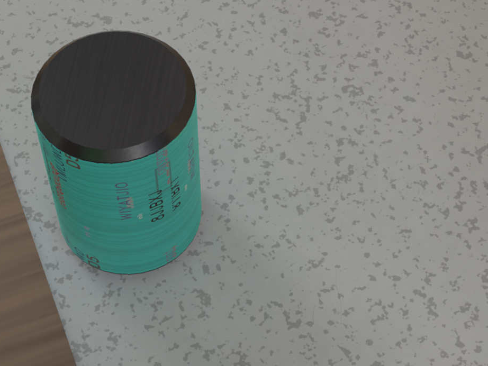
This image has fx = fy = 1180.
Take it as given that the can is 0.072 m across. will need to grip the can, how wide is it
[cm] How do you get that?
Physical span = 7.2 cm (as stated)
There's nothing to calculate: the width is 7.2 cm.
